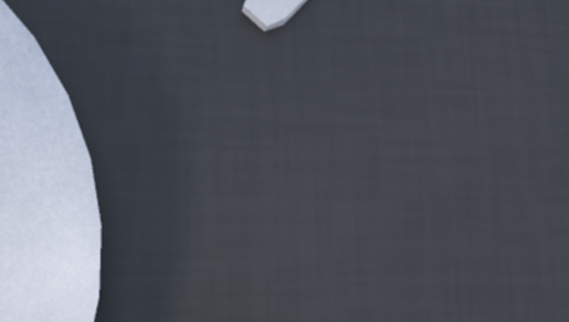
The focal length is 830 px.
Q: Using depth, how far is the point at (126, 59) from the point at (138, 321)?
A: 0.078 meters.
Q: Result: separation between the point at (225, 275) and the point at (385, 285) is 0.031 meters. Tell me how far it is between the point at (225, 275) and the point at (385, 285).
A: 0.031 meters.
